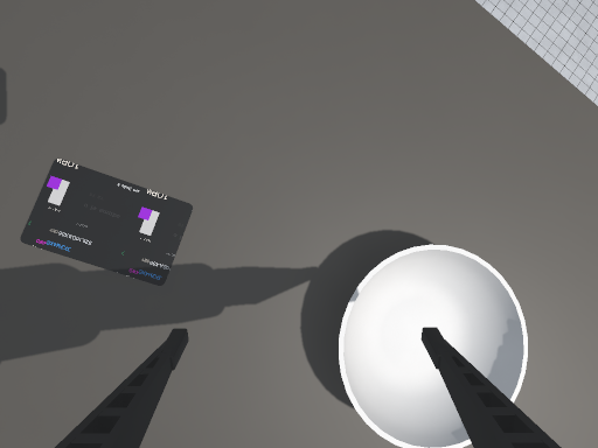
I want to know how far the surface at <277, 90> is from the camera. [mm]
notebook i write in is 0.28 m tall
About 236mm.
